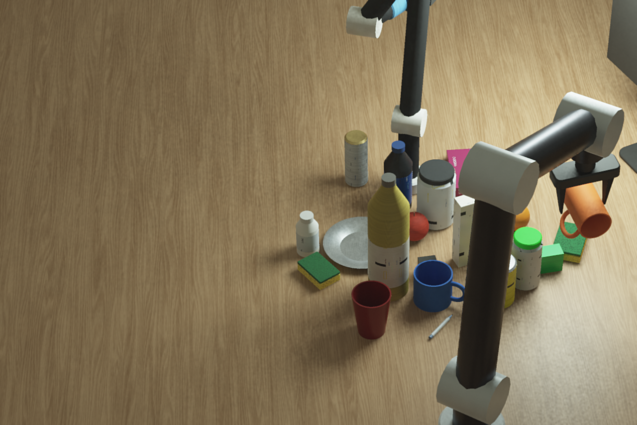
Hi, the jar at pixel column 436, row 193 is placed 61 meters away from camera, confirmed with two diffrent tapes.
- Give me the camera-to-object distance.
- Roughly 3.8 meters. The 61 meters figure must have the wrong number or unit.
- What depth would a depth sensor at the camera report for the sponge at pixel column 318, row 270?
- 3.75 meters.
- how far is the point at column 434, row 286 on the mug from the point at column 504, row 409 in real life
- 0.32 meters.
